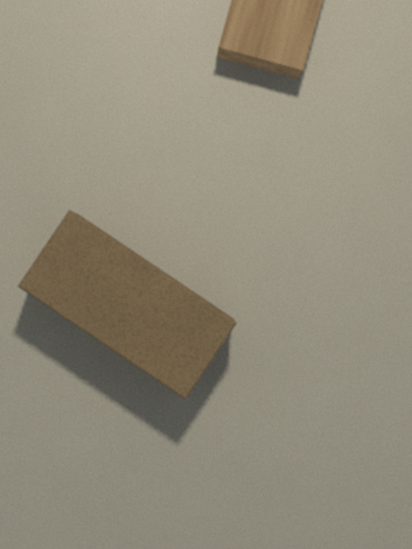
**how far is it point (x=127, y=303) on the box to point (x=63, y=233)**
About 39 millimetres.

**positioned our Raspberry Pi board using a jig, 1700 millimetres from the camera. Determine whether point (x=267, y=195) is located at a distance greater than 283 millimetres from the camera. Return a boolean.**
True

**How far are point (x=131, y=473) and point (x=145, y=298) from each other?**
About 87 millimetres.

